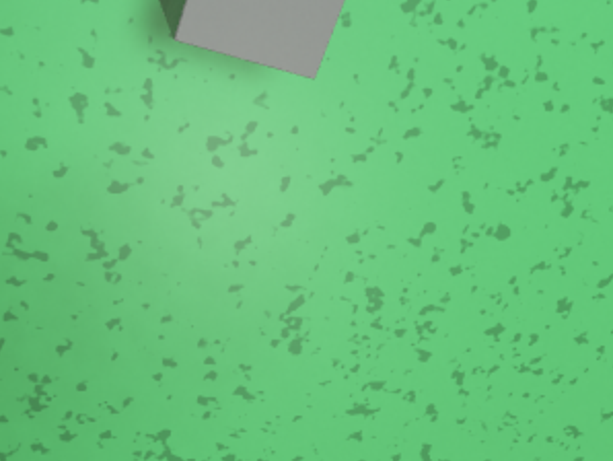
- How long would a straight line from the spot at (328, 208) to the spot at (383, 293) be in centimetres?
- 4.5 cm
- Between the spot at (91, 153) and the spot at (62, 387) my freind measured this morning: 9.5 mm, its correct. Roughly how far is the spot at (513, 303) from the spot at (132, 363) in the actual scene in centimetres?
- 14.9 cm
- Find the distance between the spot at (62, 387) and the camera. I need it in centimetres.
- 34.4 cm
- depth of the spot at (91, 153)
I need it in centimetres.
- 30.3 cm
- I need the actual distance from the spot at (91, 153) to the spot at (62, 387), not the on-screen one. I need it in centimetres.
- That 9.5 mm doesn't fit this picture. I'd estimate 9.5 cm.
